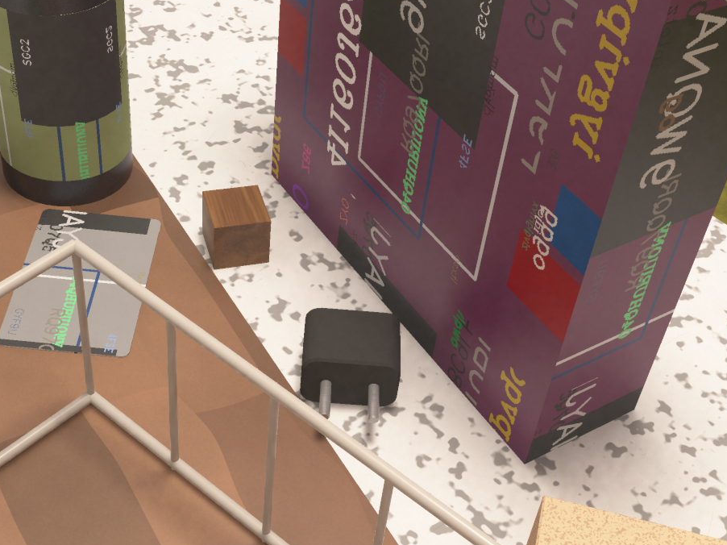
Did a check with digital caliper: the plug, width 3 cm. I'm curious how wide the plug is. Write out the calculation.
Actual size = 3.0 cm (given)
There's nothing to calculate: the width is 3.0 cm.
